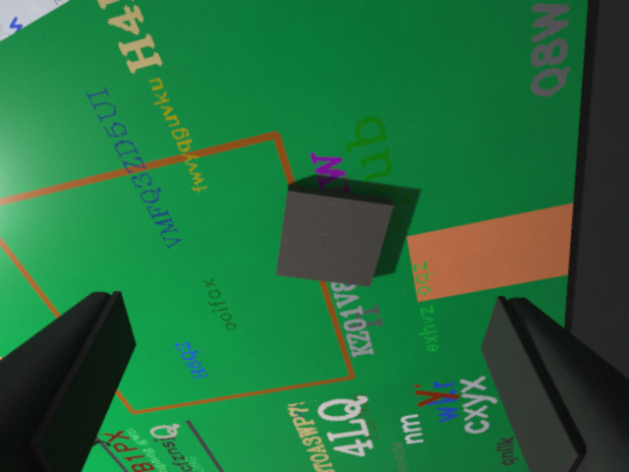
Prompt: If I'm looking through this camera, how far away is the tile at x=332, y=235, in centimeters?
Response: About 20.4 centimeters

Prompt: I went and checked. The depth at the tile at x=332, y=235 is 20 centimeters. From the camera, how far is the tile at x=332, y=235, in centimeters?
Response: 20 centimeters

